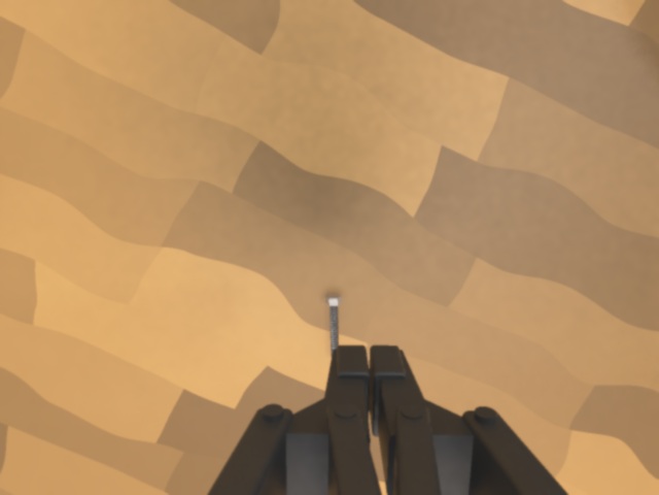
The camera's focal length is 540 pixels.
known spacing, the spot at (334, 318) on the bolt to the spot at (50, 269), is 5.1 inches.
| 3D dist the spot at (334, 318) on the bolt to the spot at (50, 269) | 5.1 inches |
